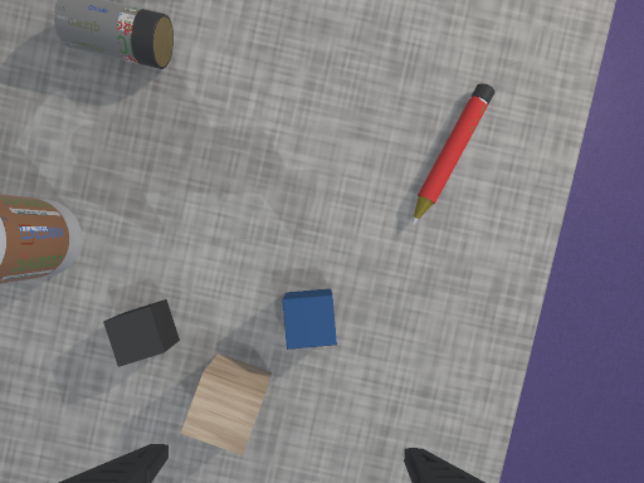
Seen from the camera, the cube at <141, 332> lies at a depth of 26 centimeters.
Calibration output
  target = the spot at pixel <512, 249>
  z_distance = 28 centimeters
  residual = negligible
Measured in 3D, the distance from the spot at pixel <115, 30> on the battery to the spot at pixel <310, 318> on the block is 20 centimeters.
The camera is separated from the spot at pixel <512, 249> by 28 centimeters.
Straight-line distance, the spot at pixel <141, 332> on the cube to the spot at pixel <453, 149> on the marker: 22 centimeters.
